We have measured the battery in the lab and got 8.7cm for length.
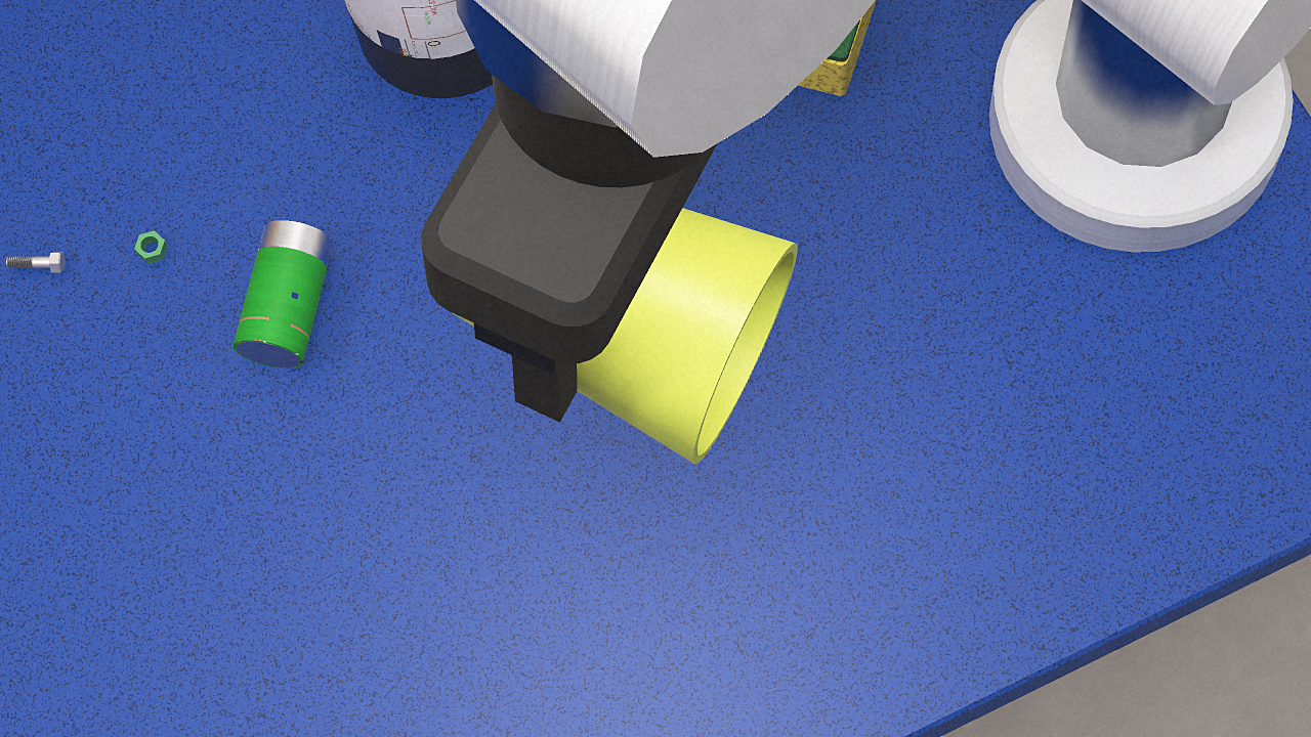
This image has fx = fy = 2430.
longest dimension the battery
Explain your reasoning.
True size = 8.7 cm (your figure)
Answer: 8.7 cm
